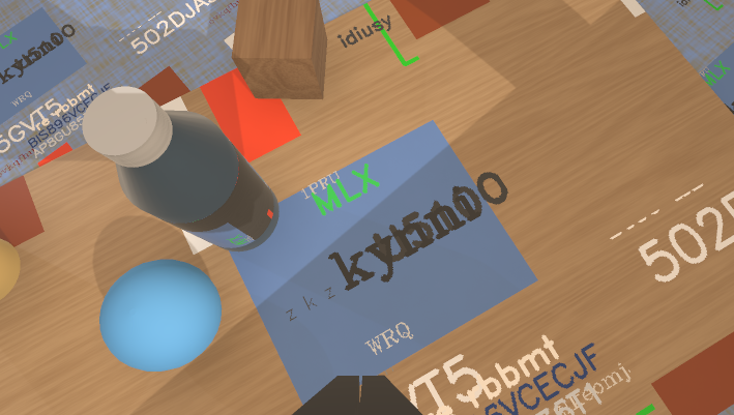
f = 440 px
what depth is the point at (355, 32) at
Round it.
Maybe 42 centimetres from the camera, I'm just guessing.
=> 35 centimetres
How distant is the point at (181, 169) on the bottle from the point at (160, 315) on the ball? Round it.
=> 9 centimetres
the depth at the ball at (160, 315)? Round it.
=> 24 centimetres
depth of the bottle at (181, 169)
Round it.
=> 20 centimetres
